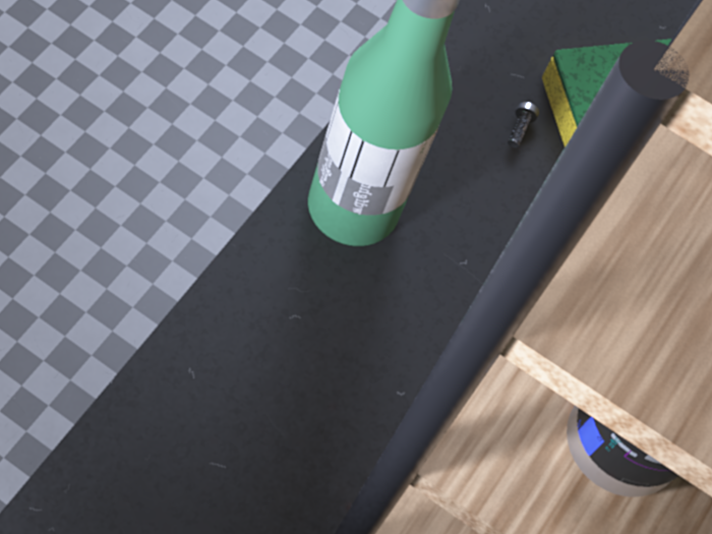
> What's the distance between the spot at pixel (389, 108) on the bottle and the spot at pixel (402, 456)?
approx. 0.22 metres
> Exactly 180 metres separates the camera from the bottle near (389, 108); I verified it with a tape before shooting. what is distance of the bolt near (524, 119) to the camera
approx. 0.911 metres
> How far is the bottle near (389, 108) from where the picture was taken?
About 0.729 metres, going by the photo. Is 180 metres a typo?
